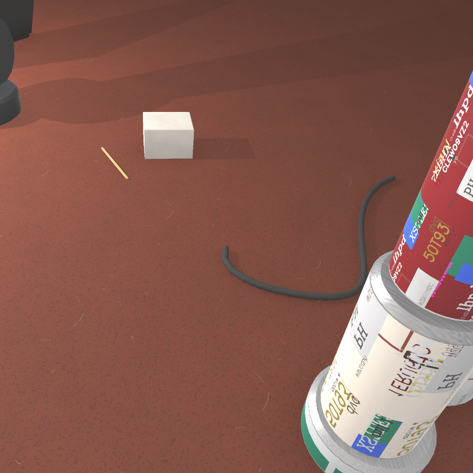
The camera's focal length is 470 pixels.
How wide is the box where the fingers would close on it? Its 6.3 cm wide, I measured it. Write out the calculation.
Actual span ≈ 6.3 cm, as given
No estimate is needed, so the answer is 6.3 cm.
